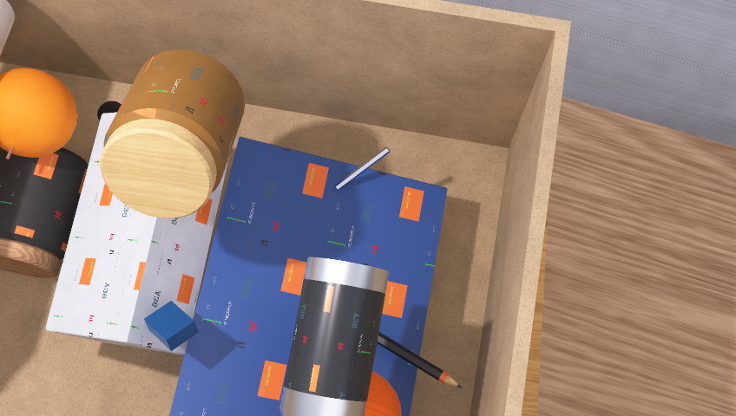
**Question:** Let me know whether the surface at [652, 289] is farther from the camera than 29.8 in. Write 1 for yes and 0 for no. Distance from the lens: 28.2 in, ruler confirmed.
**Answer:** 0

